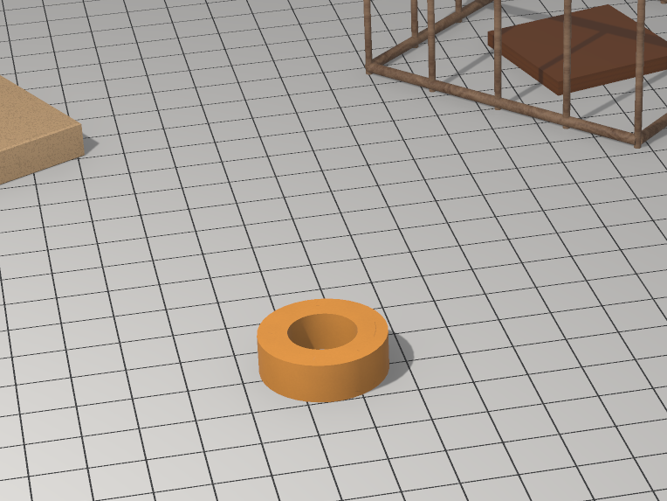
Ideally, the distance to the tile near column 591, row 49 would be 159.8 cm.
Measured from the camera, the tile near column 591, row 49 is 130.9 cm away.
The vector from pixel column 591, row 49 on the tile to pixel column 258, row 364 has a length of 38.1 cm.
